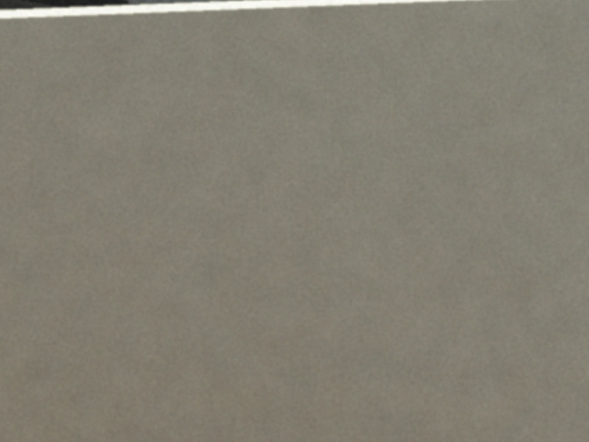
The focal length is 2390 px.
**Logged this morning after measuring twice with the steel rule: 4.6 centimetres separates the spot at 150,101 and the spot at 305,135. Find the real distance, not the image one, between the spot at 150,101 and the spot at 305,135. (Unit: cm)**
4.6

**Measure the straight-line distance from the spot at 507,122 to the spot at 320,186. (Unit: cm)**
5.8

